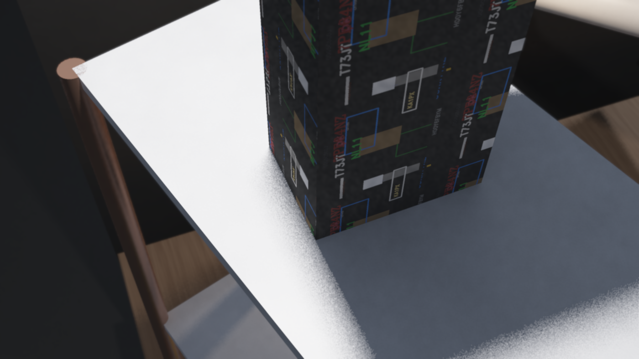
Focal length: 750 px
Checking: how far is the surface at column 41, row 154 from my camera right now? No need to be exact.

192 centimetres.

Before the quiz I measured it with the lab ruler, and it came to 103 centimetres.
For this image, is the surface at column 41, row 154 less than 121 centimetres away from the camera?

Yes.

